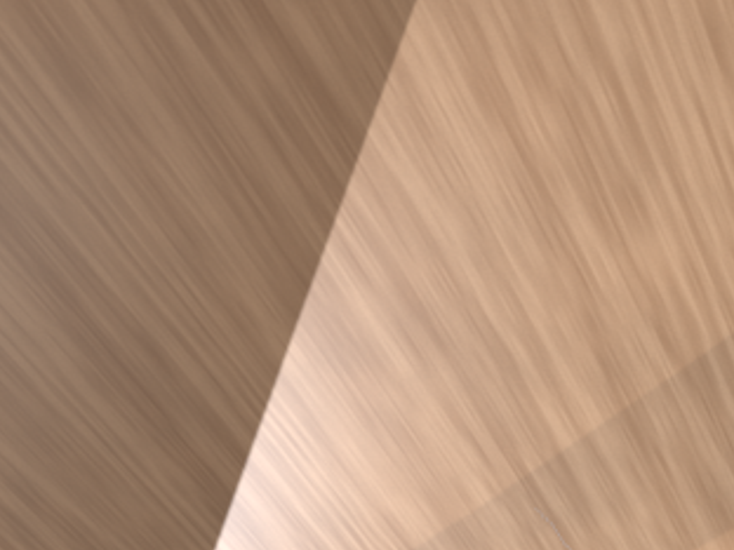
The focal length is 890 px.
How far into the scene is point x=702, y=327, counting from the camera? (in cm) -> 24.5
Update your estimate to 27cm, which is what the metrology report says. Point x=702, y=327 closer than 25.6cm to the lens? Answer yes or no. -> no
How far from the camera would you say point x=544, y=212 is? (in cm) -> 24.7
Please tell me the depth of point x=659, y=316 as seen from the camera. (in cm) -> 26.8
